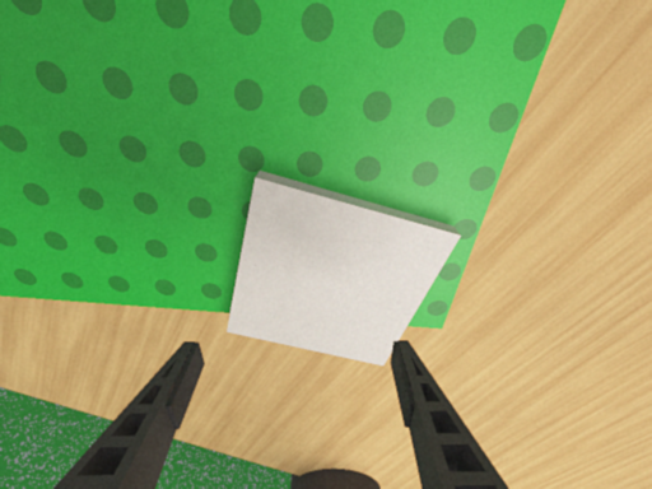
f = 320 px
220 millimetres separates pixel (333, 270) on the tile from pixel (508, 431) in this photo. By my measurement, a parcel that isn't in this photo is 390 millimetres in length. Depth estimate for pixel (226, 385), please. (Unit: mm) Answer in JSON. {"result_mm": 235}
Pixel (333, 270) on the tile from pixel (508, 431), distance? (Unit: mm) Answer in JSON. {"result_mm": 220}
